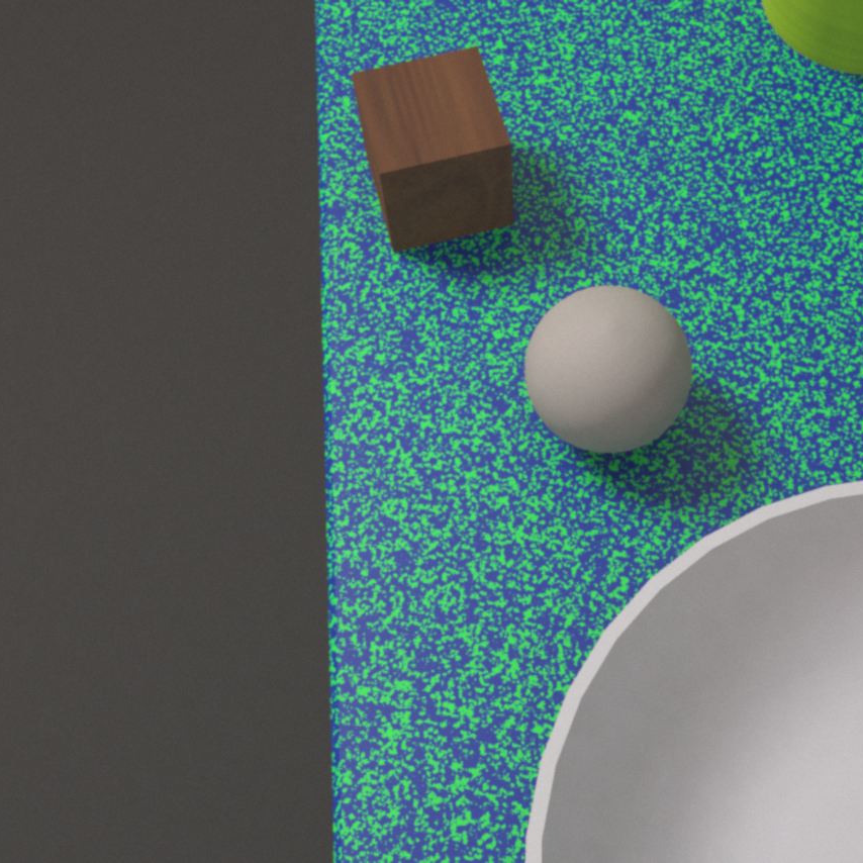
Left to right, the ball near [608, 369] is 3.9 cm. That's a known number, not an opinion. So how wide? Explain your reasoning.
Physical size = 3.9 cm (from the question)
Answer: 3.9 cm
